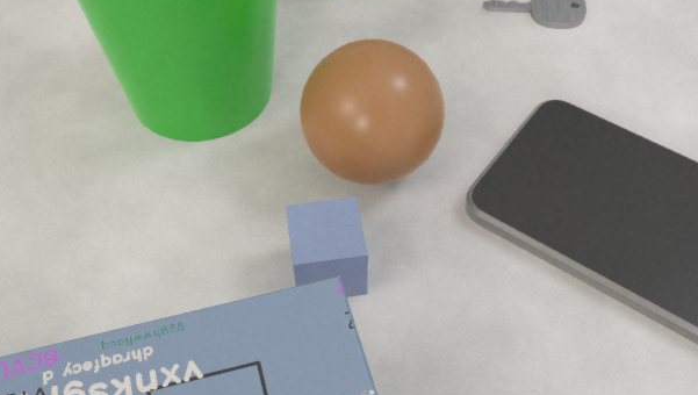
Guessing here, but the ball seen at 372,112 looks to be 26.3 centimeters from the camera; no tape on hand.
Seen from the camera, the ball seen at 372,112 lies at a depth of 30.5 centimeters.
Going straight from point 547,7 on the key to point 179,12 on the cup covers 19.2 centimeters.
